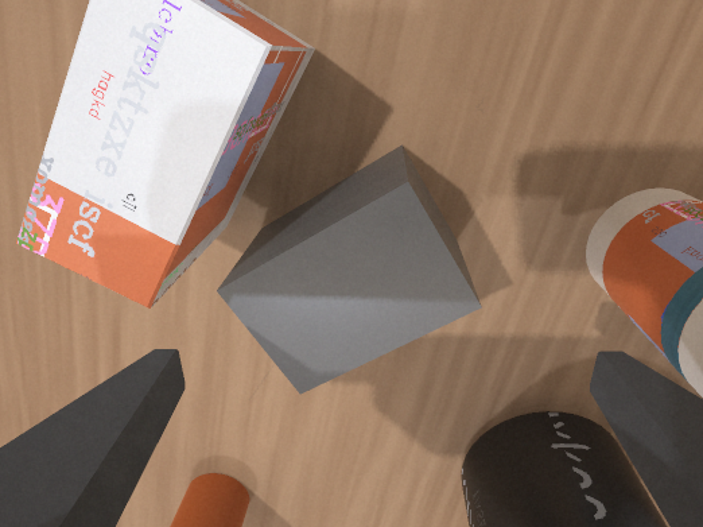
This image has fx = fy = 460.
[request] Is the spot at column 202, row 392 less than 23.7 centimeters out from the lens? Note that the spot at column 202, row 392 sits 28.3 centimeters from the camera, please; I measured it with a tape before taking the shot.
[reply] no
